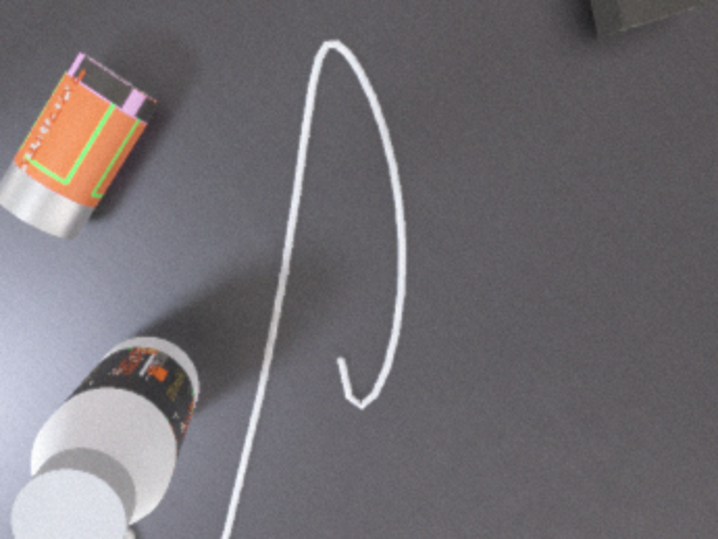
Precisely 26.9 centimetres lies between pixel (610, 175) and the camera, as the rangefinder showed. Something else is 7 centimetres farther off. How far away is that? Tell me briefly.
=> That would be 33.9 centimetres.
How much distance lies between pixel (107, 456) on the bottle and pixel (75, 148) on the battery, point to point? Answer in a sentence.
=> In the real scene, pixel (107, 456) on the bottle and pixel (75, 148) on the battery are separated by 10.5 centimetres, point to point.
